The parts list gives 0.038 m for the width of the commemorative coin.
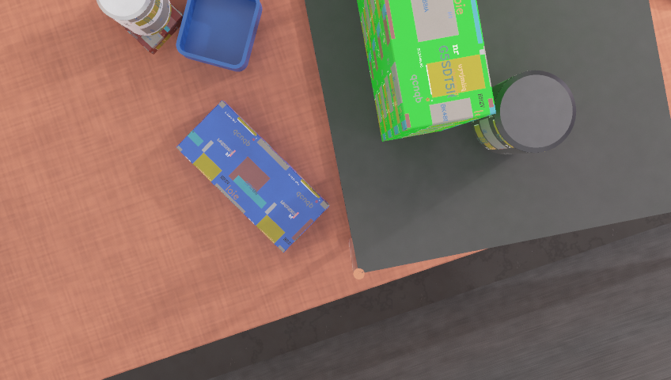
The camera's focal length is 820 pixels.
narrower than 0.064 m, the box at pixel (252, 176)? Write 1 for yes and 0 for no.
0
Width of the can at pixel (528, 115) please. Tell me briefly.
Approximately 0.063 m.
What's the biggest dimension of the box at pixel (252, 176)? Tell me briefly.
Maybe 0.195 m.
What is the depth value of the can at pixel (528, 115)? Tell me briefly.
About 0.653 m from the camera.
